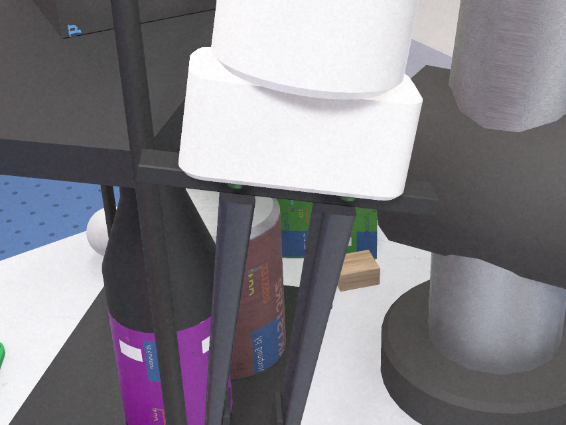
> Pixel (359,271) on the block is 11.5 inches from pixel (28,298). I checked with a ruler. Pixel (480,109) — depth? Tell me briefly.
The depth is 24.7 inches.
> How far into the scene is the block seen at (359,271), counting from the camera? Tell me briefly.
34 inches from the camera.
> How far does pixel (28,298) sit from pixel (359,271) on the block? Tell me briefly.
Straight line: 11.5 inches.
